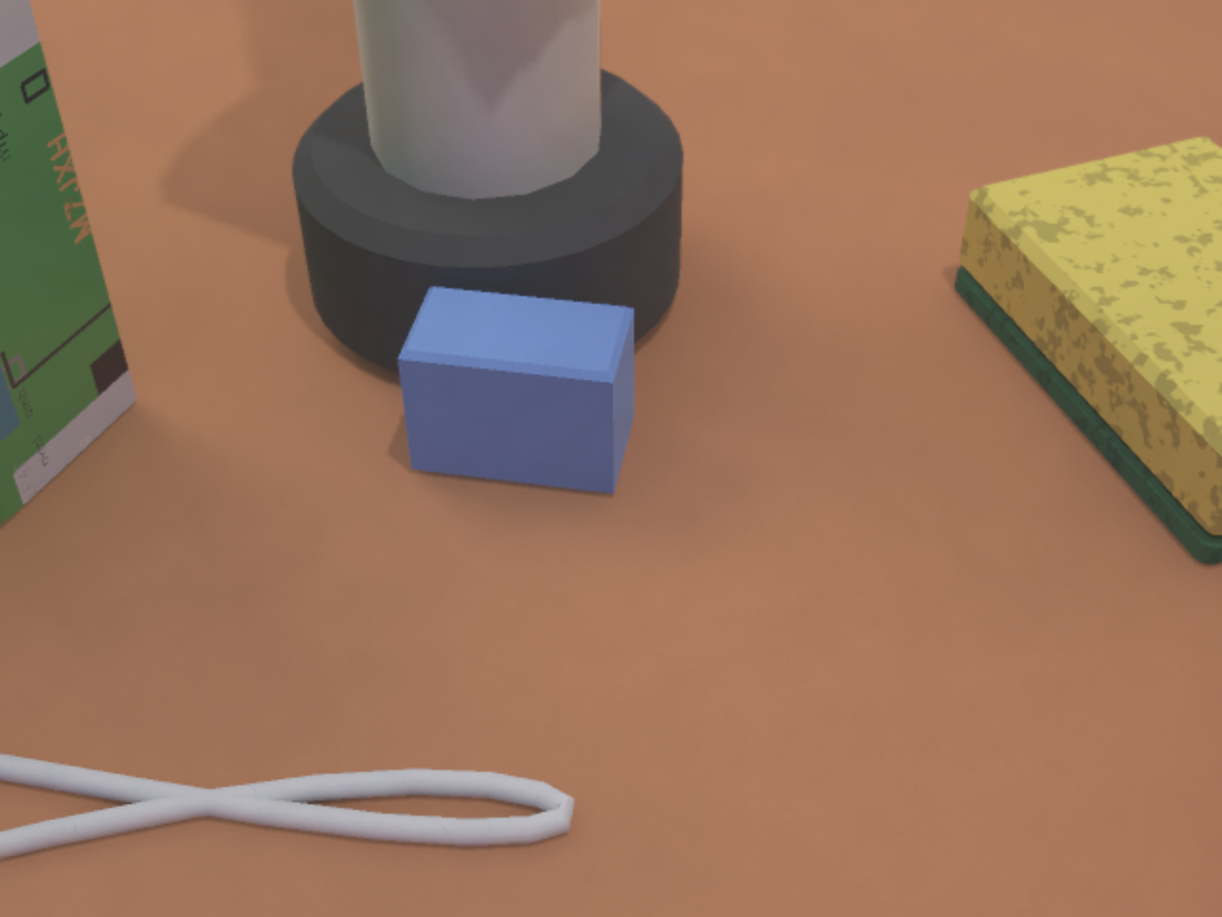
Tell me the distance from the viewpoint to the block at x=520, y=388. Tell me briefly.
I'd estimate 271 millimetres.
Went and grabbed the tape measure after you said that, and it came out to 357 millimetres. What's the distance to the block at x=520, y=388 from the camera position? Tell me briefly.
It's 357 millimetres, as stated.
